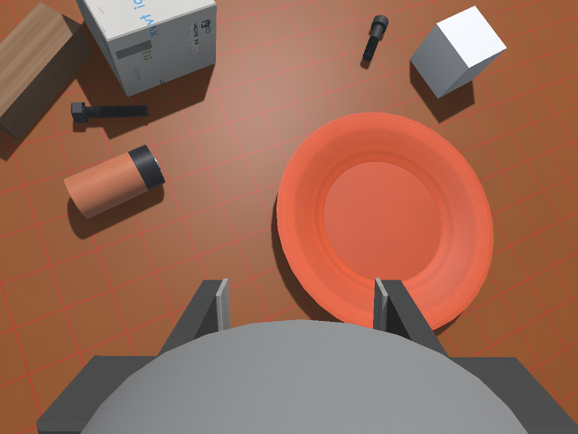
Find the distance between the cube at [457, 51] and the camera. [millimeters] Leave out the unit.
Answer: 279
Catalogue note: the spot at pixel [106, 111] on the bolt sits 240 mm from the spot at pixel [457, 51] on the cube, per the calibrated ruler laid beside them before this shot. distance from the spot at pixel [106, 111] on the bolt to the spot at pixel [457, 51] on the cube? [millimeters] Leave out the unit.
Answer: 240
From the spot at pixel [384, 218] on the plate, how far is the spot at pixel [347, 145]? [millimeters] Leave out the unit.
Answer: 57
